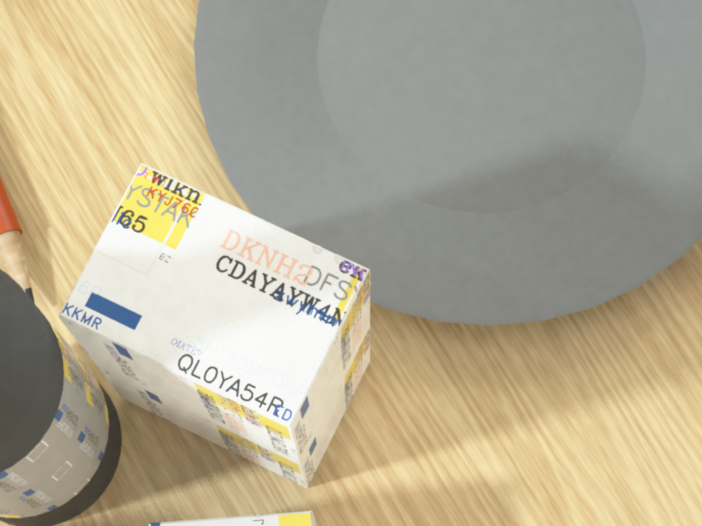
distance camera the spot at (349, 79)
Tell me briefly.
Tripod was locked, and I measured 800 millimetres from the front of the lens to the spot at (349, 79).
Depth: 800 millimetres.

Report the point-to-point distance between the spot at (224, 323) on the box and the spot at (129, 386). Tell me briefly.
116 millimetres

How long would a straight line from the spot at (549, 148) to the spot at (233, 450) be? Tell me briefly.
It comes to 201 millimetres.

